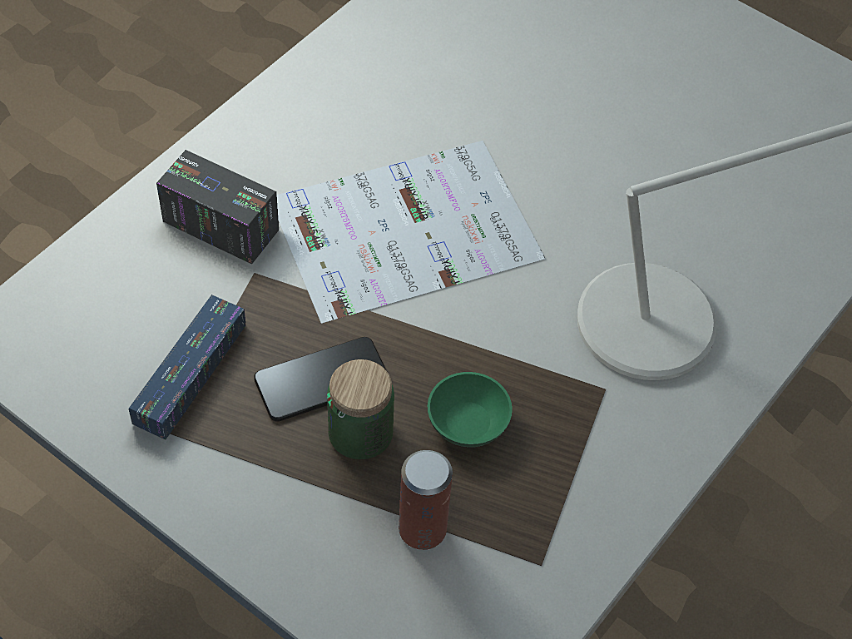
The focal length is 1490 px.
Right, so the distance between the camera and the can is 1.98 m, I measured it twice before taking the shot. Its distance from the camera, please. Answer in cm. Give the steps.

Depth ≈ 198.0 cm (as stated)
So the depth is 198.0 cm.
